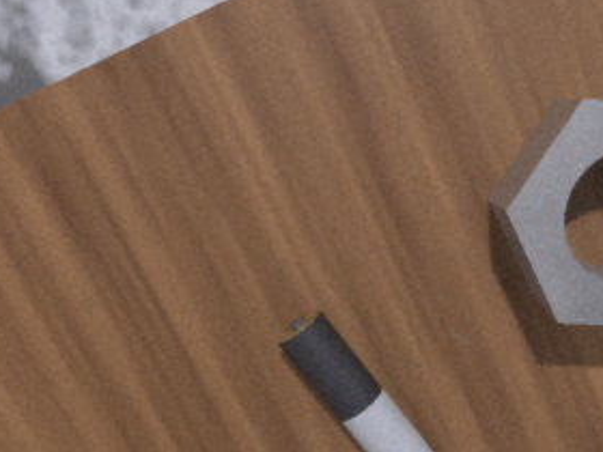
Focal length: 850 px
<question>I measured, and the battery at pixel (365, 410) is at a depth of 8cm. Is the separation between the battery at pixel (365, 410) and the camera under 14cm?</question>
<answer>Yes</answer>
